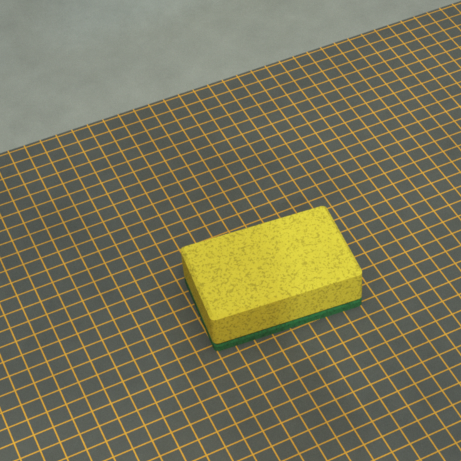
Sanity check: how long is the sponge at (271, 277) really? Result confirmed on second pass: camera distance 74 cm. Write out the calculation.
Distance from the camera = 74.0 cm (given)
Endpoints: (193, 301), (350, 251)
Span in pixels = √((350 - 193)² + (301 - 251)²) = 165 px
Focal length ≈ 1270 px
Real span = distance from the camera × span in pixels / focal length = 74.0 × 165 / 1270 = 9.6 cm
